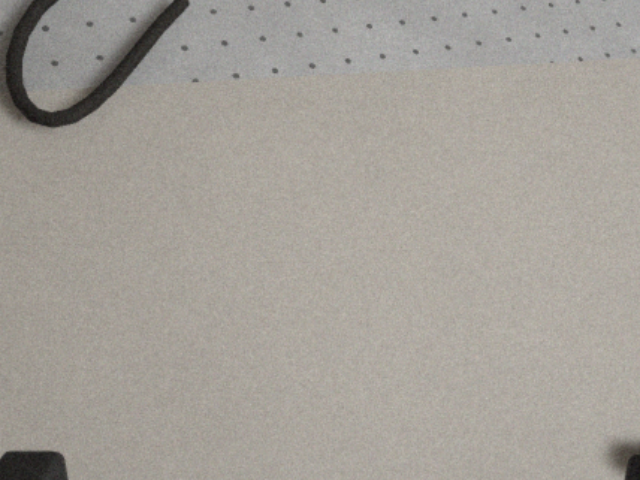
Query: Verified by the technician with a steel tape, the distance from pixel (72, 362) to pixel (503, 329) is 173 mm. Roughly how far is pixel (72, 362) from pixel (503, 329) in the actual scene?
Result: It comes to 173 mm.
